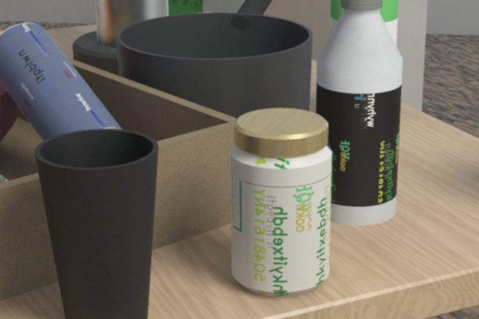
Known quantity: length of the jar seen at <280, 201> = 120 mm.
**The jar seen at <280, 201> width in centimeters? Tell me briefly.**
6.3 cm

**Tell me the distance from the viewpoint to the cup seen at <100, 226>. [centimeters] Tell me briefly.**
The depth is 64.7 cm.

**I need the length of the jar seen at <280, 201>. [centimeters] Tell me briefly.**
Based on your figure, 12 cm.

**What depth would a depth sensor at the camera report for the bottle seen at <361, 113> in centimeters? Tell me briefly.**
Depth: 80.7 cm.

